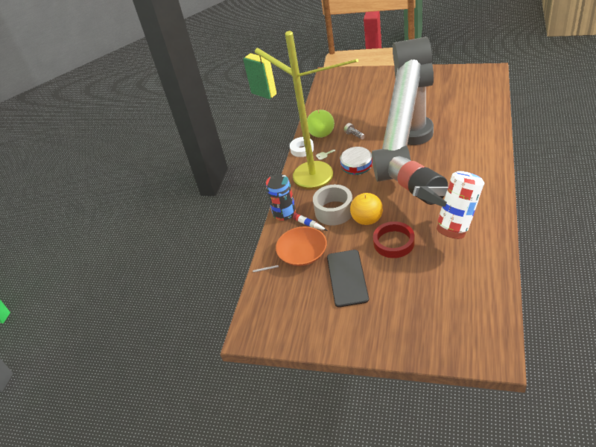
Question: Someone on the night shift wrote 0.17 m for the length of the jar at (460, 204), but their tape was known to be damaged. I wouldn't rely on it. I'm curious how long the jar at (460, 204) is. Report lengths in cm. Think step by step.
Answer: Depth ≈ 129.7 cm
Opposite edges: (448, 237), (470, 173)
Size in the image = sqrt((470 - 448)^2 + (237 - 173)^2) = 68 px
Focal length ≈ 610 px
Physical size = depth * size in the image / focal length = 129.7 * 68 / 610 = 14.5 cm
